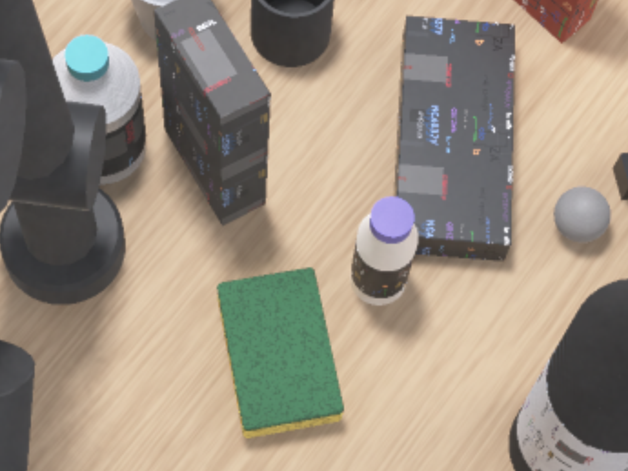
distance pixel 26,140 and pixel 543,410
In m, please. ~0.372 m.
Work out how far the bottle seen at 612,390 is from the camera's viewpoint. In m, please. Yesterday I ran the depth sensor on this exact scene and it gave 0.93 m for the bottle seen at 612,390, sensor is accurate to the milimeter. 0.93 m.
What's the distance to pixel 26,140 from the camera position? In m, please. ~0.949 m.
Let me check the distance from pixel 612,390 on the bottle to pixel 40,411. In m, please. ~0.437 m.
